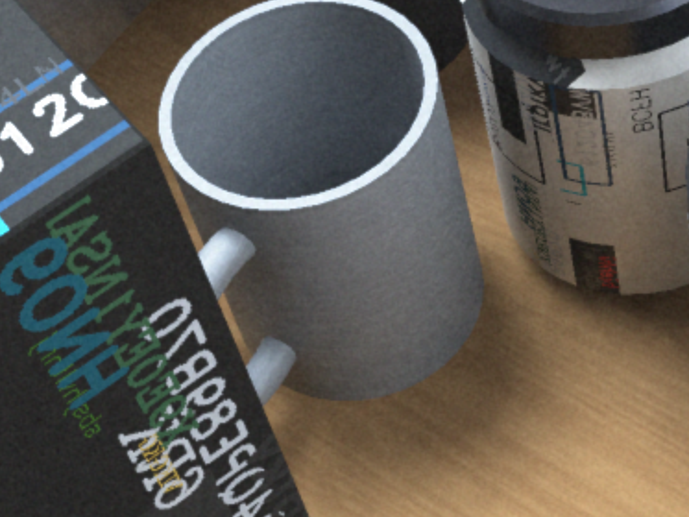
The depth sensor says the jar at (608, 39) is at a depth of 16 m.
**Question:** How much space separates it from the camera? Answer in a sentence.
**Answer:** It looks closer to 16.4 in, so I'd double-check that 16 m.

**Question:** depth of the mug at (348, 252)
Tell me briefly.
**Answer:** 17.4 in.

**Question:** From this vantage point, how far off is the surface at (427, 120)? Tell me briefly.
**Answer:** 17.1 in from the camera.

